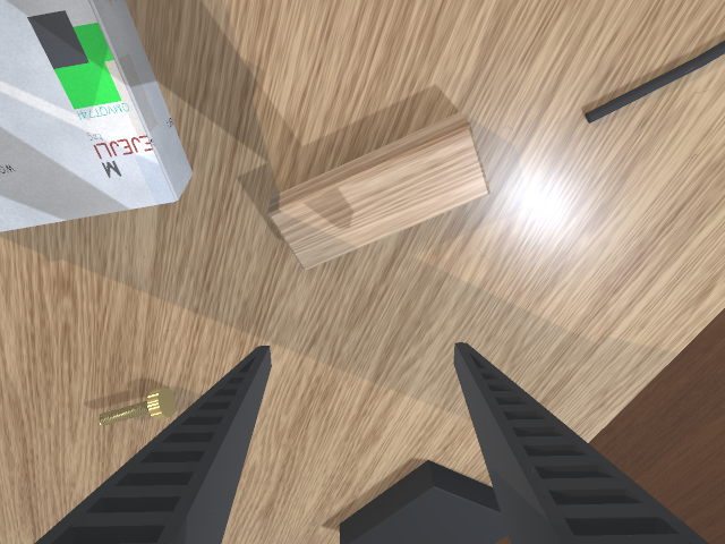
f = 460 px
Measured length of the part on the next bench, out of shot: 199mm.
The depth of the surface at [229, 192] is 217mm.
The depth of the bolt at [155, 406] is 276mm.
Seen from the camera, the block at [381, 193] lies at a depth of 202mm.
